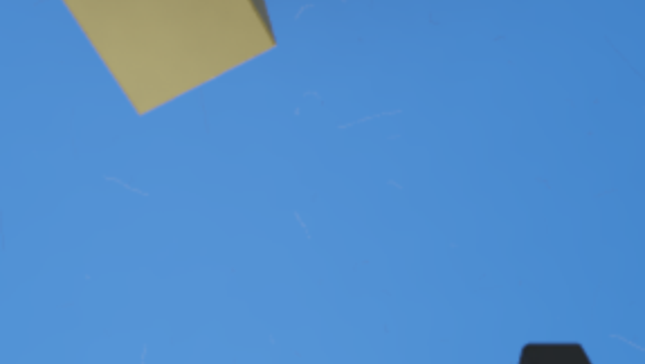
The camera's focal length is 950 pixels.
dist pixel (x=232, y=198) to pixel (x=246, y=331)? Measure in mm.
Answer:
64 mm
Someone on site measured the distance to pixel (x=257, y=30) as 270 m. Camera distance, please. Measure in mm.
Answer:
Roughly 266 mm. The 270 m figure must have the wrong number or unit.
